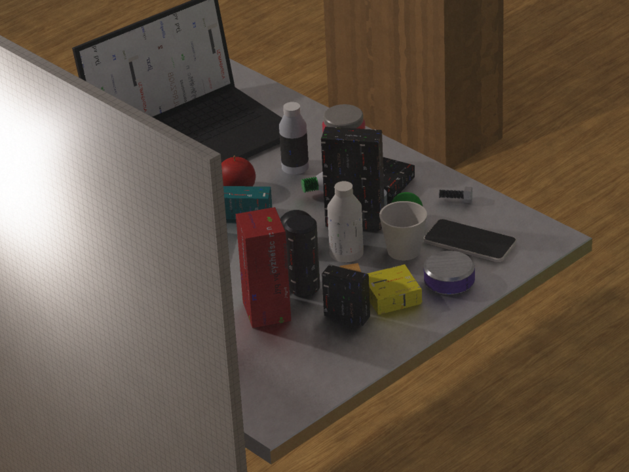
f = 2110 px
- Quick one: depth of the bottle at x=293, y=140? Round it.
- 3.8 m
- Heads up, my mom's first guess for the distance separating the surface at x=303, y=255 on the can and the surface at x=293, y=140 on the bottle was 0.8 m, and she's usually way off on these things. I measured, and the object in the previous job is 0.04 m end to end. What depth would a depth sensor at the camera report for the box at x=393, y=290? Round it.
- 3.5 m
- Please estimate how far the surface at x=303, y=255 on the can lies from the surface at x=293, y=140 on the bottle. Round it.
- 0.4 m
